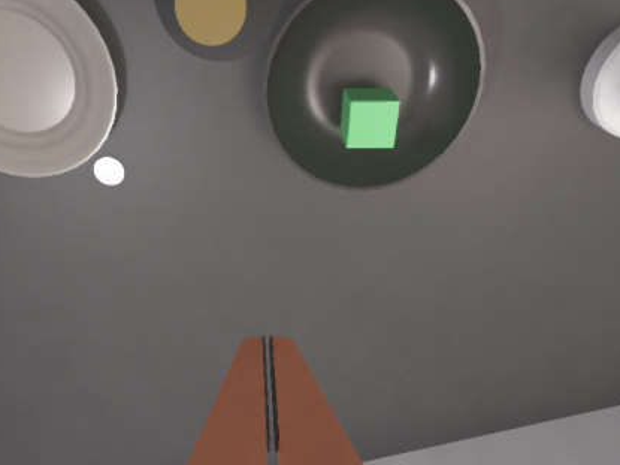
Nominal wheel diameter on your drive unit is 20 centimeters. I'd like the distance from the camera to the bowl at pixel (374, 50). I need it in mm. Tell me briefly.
Roughly 379 millimeters.
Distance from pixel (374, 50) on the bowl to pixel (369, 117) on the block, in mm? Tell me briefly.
Looks like 52 millimeters.
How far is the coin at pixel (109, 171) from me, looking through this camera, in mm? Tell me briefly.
Approximately 406 millimeters.
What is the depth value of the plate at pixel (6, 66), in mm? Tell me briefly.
355 millimeters.
